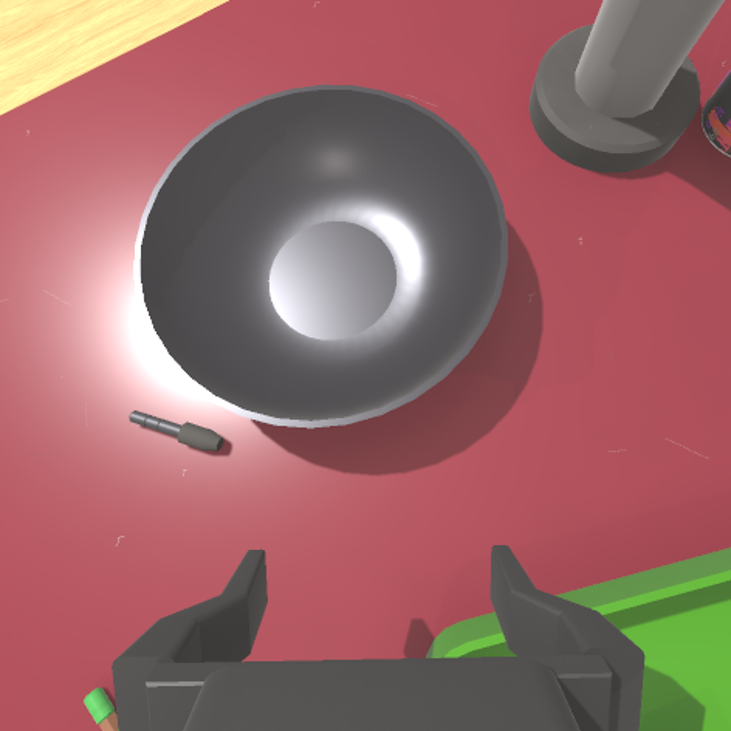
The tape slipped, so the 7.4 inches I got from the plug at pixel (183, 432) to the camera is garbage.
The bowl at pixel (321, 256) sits 11 inches from the camera.
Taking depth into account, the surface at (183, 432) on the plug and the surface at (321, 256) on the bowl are 4.7 inches apart.
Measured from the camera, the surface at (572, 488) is 9.5 inches away.
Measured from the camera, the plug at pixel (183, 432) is 10.1 inches away.
